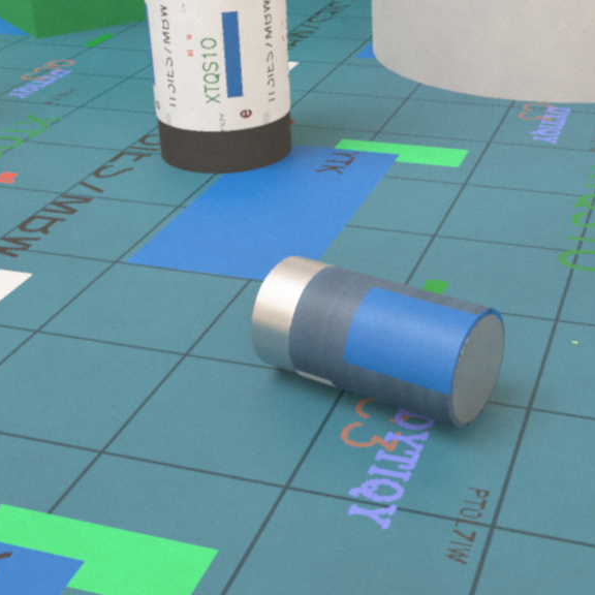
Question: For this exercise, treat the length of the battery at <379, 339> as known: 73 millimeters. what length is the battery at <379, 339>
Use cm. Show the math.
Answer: Physical size = 7.3 cm (your figure)
No estimate is needed, so the answer is 7.3 cm.
